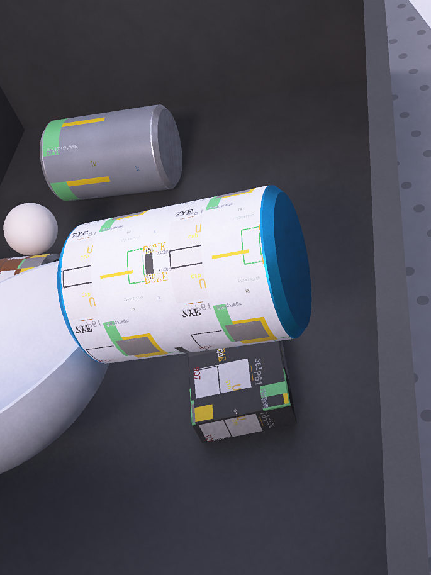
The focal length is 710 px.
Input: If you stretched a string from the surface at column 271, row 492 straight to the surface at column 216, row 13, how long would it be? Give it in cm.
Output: About 43.1 centimetres.
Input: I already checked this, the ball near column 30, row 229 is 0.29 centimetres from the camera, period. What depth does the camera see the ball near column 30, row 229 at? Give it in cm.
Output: About 51.7 centimetres, going by the photo. Is 0.29 centimetres a typo?
